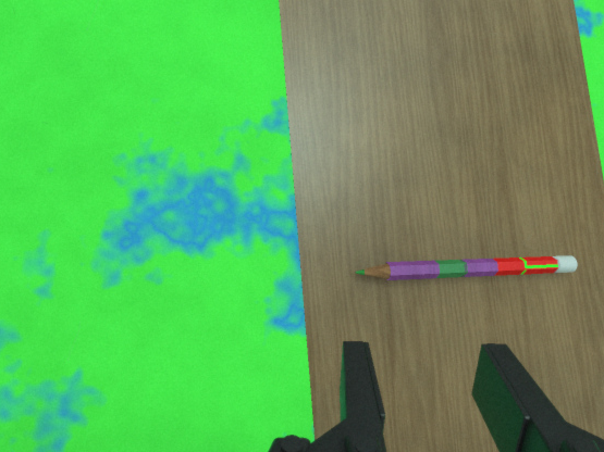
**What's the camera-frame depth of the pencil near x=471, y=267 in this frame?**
29.2 cm

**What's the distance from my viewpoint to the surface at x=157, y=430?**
24.4 cm

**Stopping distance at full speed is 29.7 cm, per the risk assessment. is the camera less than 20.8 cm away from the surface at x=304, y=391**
no

